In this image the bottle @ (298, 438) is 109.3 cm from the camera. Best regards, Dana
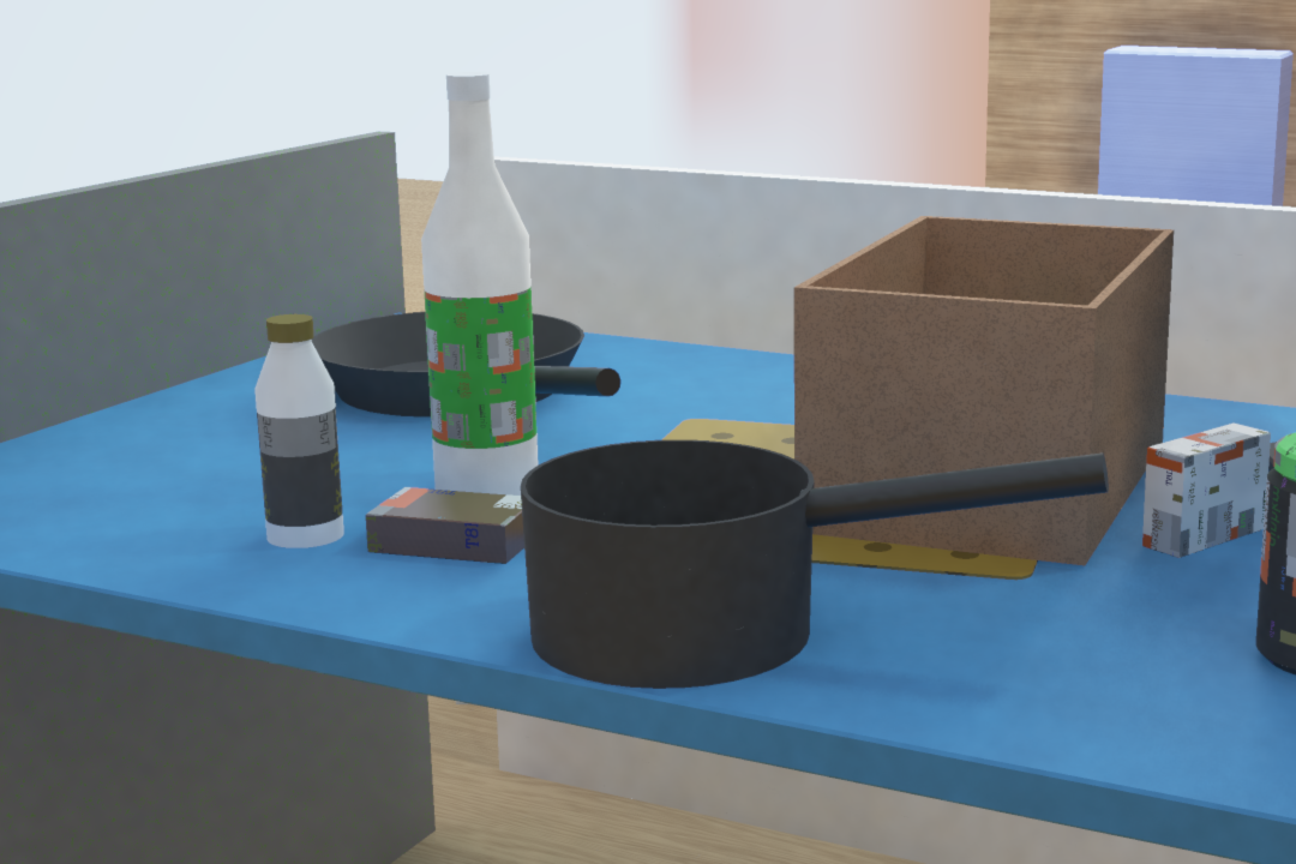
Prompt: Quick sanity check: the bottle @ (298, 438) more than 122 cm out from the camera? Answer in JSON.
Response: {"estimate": false}

